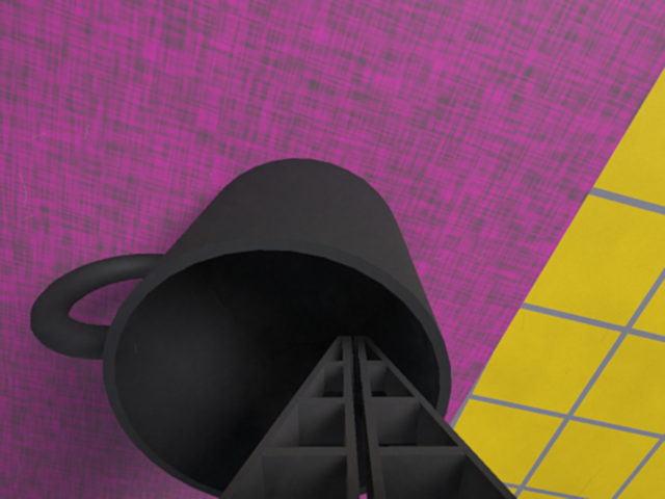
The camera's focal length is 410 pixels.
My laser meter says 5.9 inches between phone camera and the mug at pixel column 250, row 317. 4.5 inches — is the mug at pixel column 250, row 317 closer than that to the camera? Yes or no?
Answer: no
